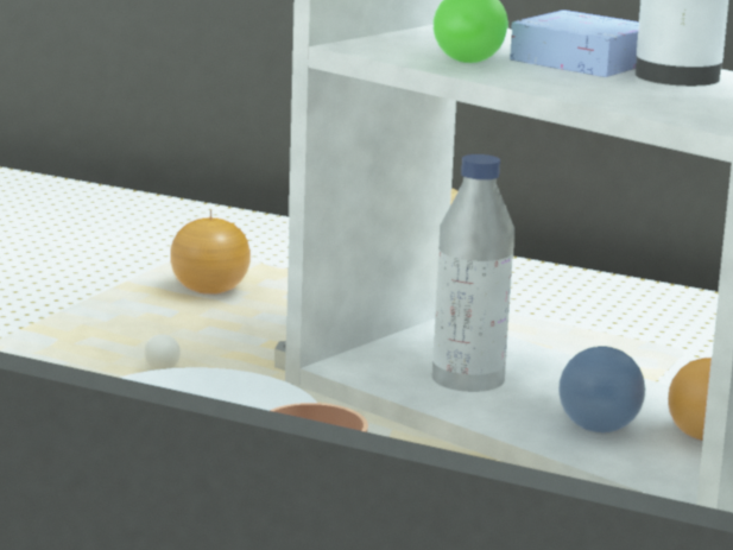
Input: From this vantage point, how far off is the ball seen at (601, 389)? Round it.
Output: 135 centimetres.
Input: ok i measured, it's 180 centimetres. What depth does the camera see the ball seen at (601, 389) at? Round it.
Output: 180 centimetres.
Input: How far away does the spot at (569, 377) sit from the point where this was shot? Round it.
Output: 182 centimetres.
